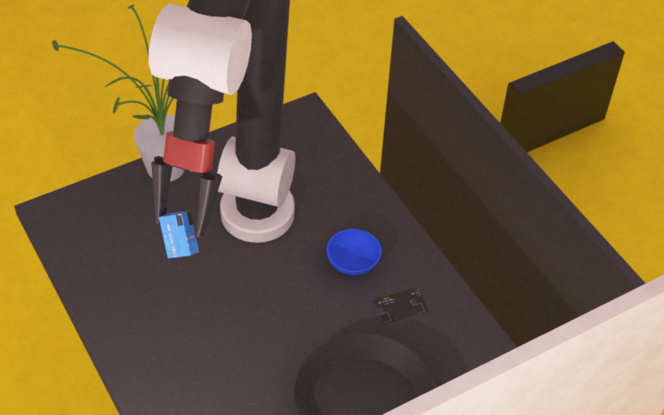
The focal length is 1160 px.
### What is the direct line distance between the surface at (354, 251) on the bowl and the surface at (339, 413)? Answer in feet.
It comes to 1.1 feet.

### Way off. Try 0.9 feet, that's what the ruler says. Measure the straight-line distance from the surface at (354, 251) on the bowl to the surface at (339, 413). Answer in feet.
I get 0.9 feet.

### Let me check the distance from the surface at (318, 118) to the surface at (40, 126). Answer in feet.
It comes to 3.4 feet.

